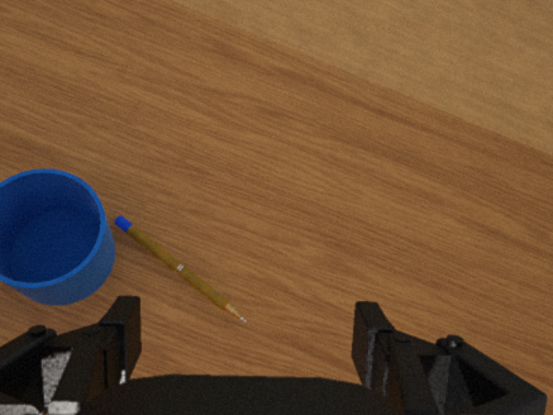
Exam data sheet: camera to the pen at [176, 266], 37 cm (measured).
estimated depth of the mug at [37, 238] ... 36 cm
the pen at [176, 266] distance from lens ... 37 cm
